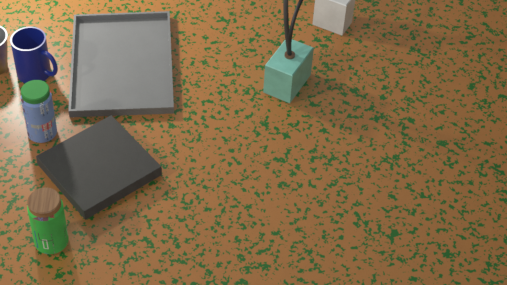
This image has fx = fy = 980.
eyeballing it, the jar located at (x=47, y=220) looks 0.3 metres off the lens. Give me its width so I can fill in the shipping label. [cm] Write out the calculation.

Depth ≈ 174.1 cm
Edges: (30, 223), (65, 217)
Size in the image = √((65 − 30)² + (223 − 217)²) = 36 px
Physical size = depth × size in the image / focal length = 174.1 × 36 / 980 = 6.4 cm
